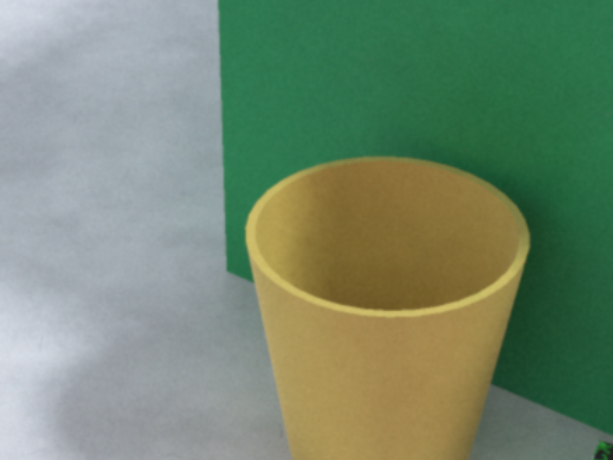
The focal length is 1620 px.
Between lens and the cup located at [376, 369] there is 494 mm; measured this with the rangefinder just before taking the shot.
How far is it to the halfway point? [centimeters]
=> 24.7 centimeters
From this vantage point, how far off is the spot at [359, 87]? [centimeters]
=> around 56 centimeters
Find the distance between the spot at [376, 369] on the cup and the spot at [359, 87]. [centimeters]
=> around 11.3 centimeters
